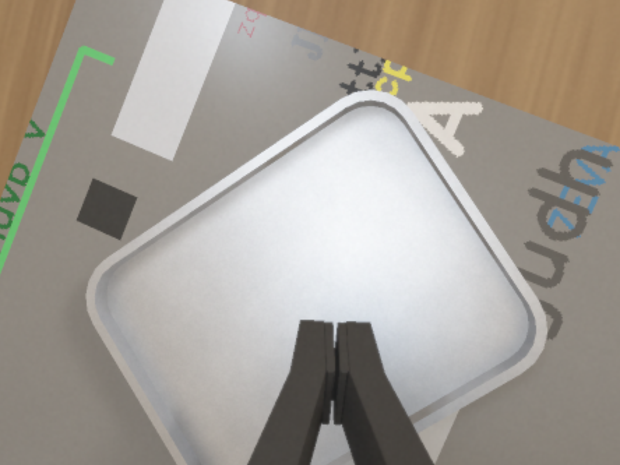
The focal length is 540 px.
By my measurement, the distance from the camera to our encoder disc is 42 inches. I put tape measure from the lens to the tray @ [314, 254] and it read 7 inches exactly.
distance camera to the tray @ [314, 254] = 7 inches
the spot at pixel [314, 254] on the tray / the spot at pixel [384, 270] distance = 1 inch
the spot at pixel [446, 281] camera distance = 7 inches
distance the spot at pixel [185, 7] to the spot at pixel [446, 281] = 5 inches
